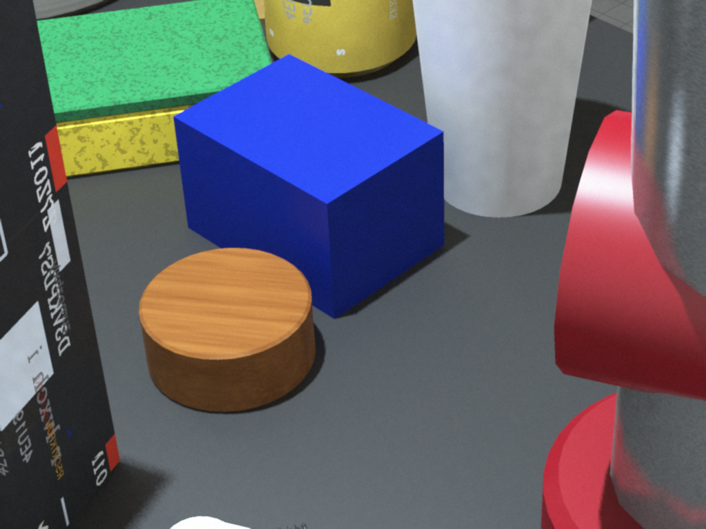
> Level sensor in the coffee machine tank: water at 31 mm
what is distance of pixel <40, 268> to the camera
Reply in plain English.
Seen from the camera, pixel <40, 268> lies at a depth of 417 mm.
